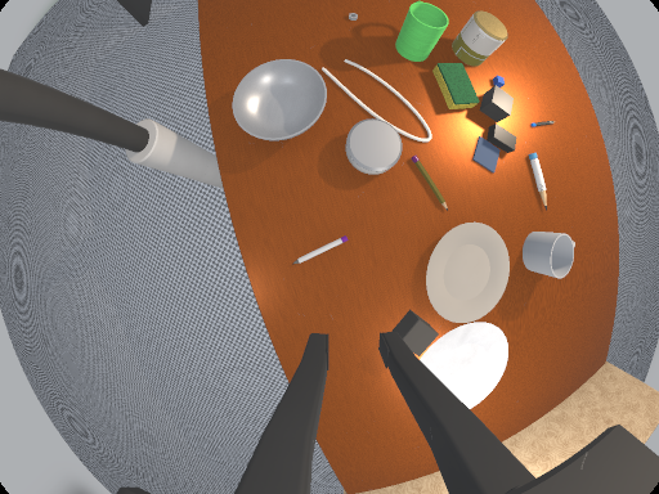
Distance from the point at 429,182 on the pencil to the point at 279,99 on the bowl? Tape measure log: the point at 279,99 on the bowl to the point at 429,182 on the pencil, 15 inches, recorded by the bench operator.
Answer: 15 inches
